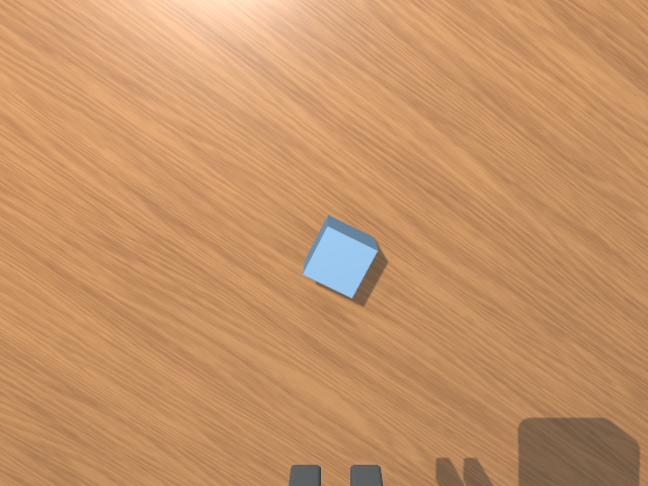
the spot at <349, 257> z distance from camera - 30 cm
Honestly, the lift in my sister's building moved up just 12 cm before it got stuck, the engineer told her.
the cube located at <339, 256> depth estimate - 30 cm
